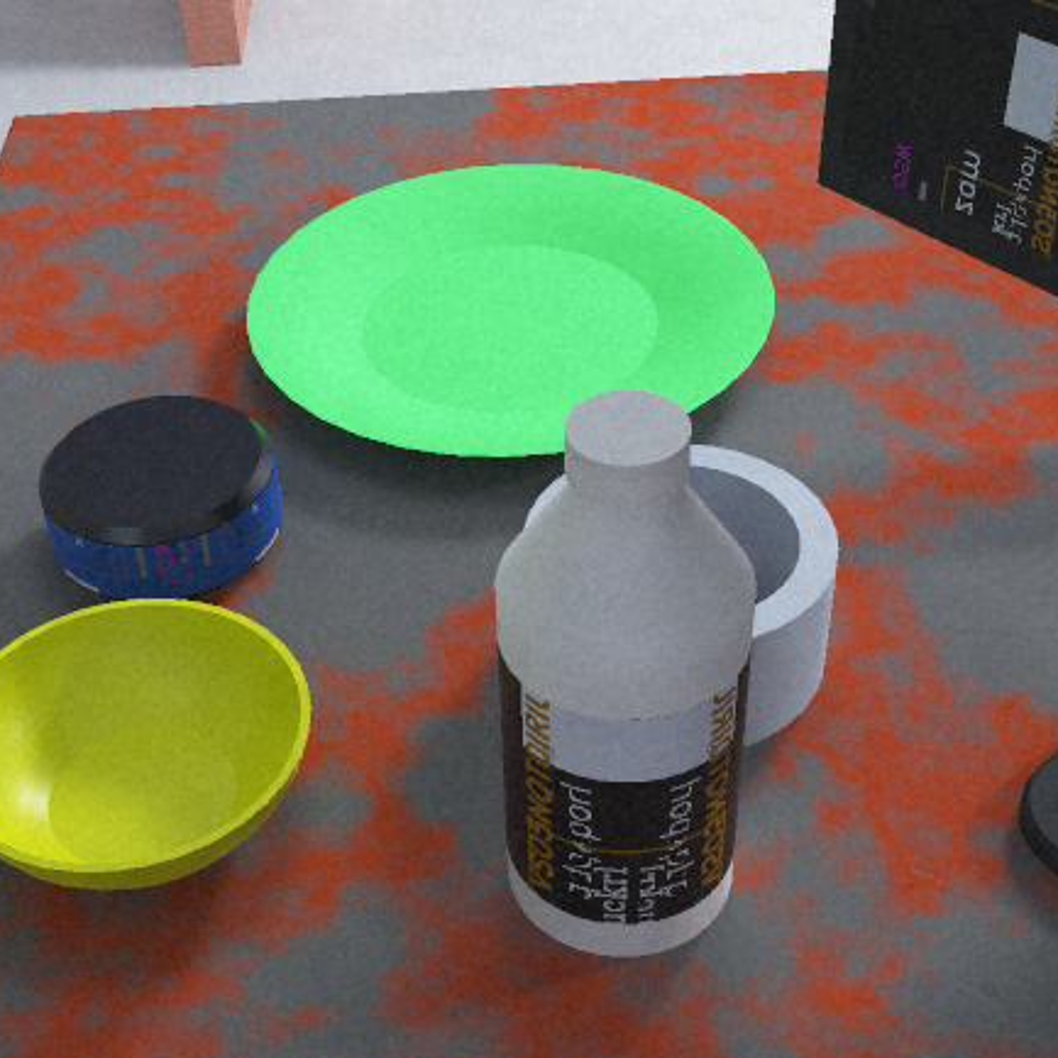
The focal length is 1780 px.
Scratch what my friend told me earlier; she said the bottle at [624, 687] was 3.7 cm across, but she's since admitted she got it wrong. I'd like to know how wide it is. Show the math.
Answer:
Depth ≈ 45.7 cm
Endpoints: (499, 674), (748, 674)
Span in the image = 748 - 499 = 249 px
Physical span = depth * span in the image / focal length = 45.7 * 249 / 1780 = 6.4 cm
